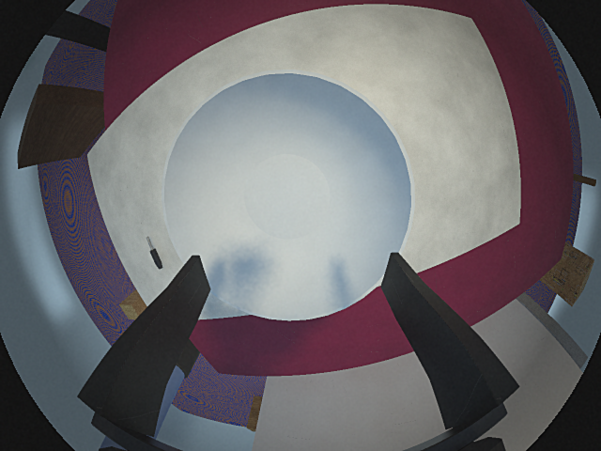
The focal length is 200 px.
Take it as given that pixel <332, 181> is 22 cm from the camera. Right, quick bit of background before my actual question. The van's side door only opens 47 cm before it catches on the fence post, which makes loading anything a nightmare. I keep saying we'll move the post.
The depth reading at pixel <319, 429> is 38.2 cm.
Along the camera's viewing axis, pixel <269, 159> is 21.7 cm out.
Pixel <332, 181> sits 22 cm from the camera.
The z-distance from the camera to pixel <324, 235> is 23.9 cm.
